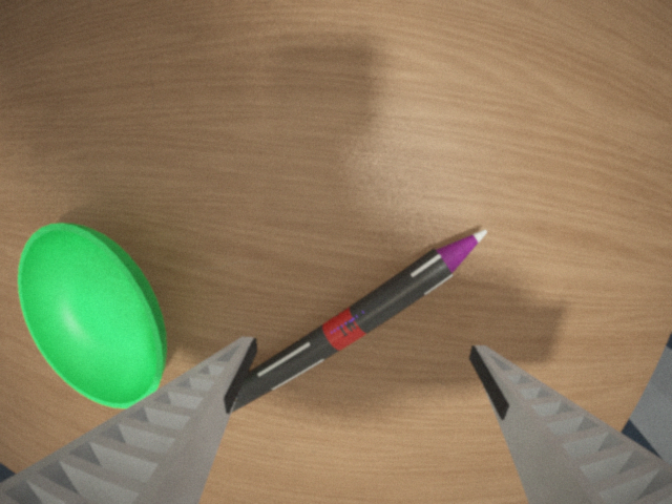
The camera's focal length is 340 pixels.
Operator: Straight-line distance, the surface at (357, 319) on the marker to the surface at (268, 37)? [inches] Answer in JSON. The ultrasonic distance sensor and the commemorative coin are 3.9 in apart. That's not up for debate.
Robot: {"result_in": 4.5}
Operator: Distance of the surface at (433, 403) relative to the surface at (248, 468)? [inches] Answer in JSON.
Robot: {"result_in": 4.6}
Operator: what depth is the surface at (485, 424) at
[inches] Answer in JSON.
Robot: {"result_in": 6.2}
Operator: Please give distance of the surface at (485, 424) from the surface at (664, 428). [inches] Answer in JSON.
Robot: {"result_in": 42.9}
